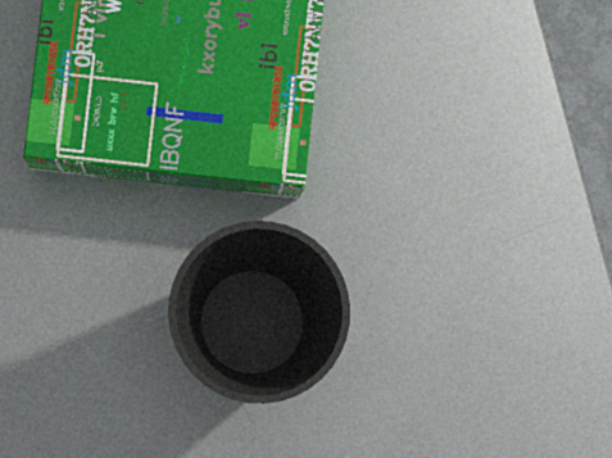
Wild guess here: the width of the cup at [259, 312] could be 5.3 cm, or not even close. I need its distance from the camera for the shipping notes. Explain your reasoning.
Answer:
Physical span: about 6.9 cm
Edge pixels: (168, 312), (349, 312)
Span in pixels = 349 - 168 = 181 px
Focal length: about 2470 px
Depth = focal length * physical span / span in pixels = 2470 * 6.9 / 181 = 94.2 cm
